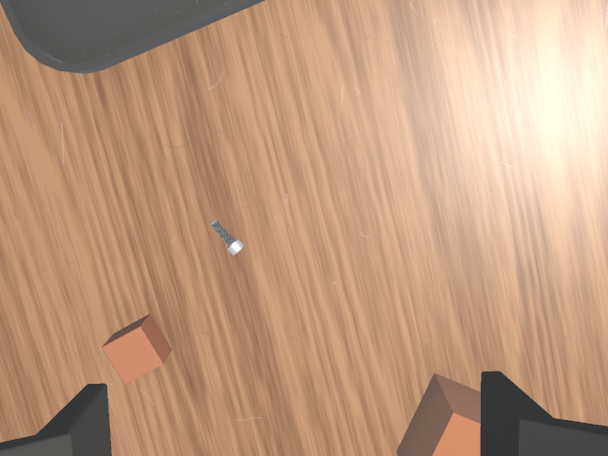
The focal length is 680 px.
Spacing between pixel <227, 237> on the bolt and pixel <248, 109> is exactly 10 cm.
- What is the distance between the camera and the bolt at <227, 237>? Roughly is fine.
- The camera is 53 cm from the bolt at <227, 237>.
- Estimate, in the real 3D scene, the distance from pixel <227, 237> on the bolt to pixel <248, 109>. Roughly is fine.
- 10 cm, going by the figure you gave.
